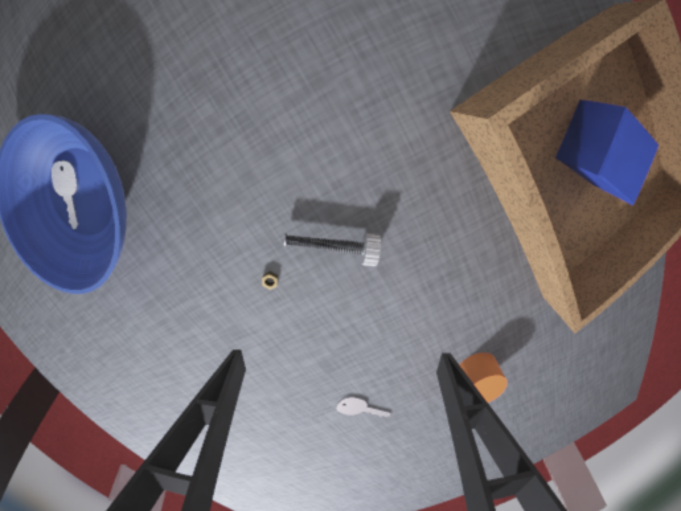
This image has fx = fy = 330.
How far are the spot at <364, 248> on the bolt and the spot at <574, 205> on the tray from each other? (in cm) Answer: 15.5
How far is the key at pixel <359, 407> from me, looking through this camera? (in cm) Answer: 27.3
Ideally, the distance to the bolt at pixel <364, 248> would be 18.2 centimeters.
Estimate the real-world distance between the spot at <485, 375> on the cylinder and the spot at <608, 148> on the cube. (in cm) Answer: 18.4
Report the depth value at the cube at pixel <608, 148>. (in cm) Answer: 13.2
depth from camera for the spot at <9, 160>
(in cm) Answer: 13.1
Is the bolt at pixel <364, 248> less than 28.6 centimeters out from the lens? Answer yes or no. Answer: Yes
